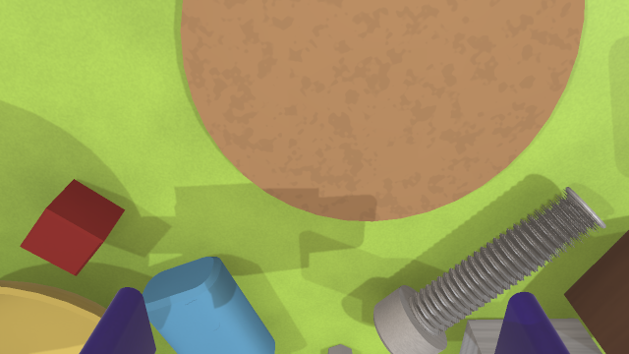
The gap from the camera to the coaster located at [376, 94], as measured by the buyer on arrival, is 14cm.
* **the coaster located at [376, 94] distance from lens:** 14cm.
